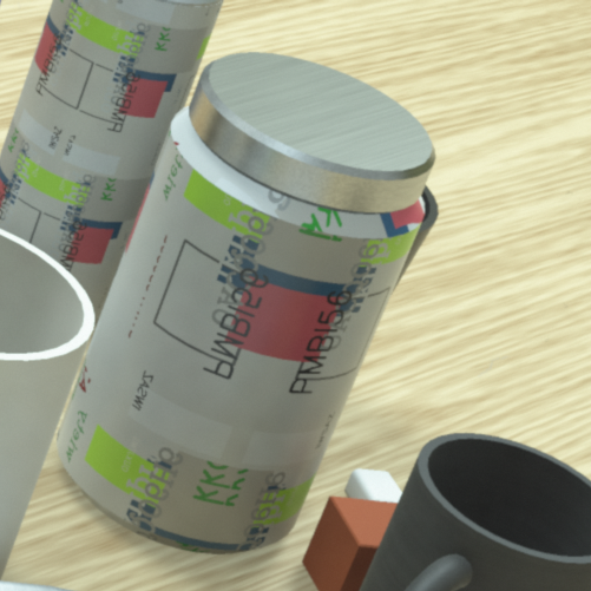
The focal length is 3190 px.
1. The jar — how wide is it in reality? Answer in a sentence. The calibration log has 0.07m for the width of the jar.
The width across the jar works out to 0.07m.
